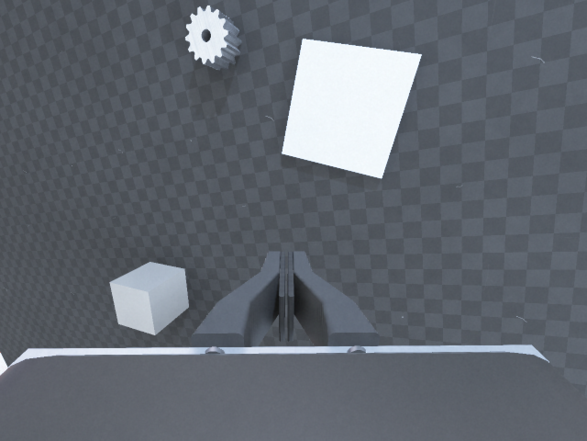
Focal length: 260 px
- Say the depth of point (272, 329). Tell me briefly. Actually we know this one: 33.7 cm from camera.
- Depth: 33.7 cm.
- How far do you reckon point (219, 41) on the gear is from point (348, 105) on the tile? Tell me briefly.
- 12.9 cm
